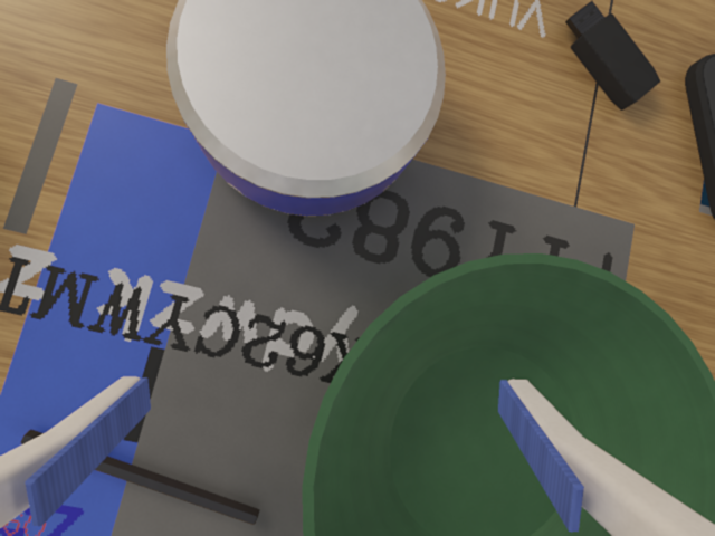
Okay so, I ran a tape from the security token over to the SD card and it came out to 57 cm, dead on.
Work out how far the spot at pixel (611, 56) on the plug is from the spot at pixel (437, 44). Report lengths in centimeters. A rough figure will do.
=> 9 cm.
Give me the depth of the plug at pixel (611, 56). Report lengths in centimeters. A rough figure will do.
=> 17 cm.
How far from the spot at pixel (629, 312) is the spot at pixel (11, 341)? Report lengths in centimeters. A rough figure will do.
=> 20 cm.
